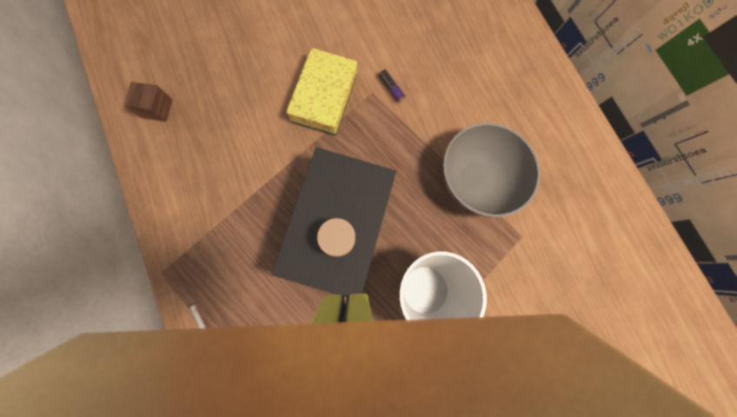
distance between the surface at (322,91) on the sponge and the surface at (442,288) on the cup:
30.5 centimeters
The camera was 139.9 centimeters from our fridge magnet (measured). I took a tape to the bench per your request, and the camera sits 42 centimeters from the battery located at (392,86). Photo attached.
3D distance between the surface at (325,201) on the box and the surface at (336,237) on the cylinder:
5.3 centimeters
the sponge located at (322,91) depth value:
39.4 centimeters
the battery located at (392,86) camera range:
42 centimeters
